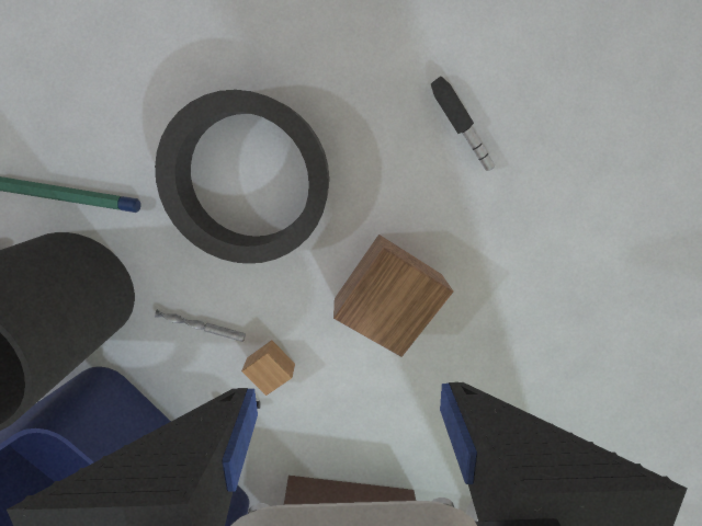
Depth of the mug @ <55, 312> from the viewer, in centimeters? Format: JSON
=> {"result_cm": 19.7}
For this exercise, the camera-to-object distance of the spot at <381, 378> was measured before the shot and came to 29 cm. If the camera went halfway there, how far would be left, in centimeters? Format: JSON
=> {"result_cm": 14.5}
